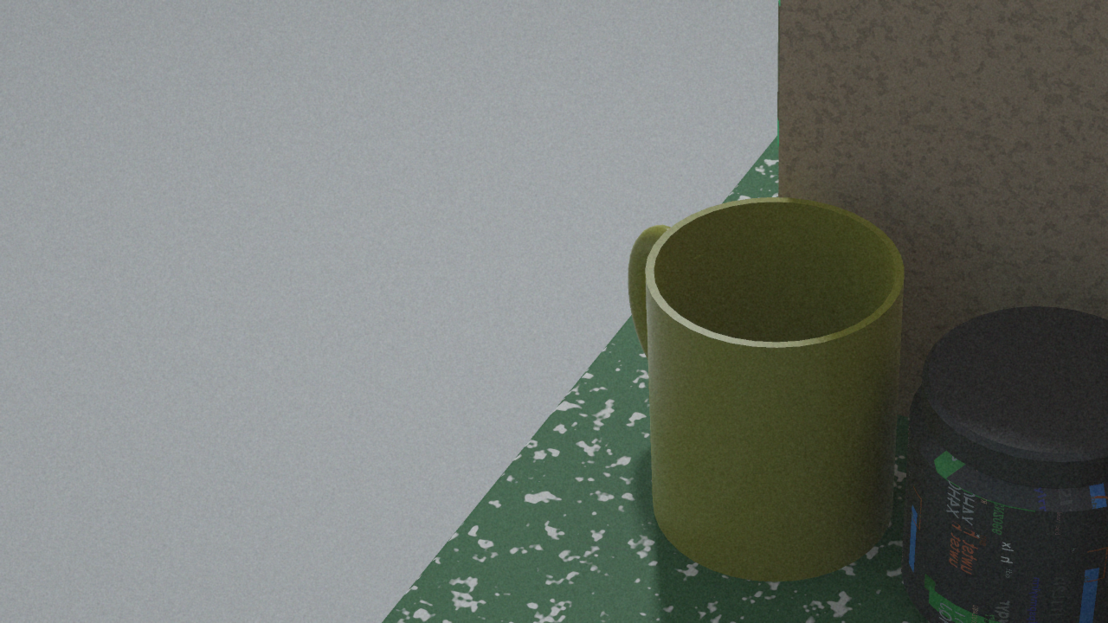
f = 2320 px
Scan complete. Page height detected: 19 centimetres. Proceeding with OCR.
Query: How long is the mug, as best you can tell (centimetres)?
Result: 14
